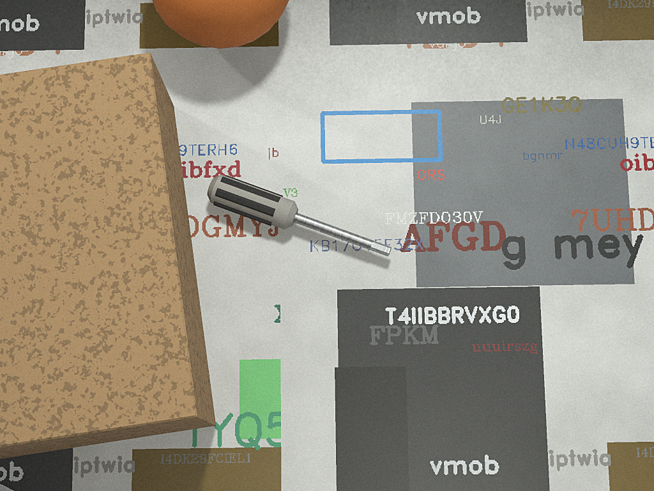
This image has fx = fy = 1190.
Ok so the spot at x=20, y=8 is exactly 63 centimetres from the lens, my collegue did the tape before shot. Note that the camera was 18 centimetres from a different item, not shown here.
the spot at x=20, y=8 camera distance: 63 centimetres
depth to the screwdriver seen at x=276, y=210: 59 centimetres
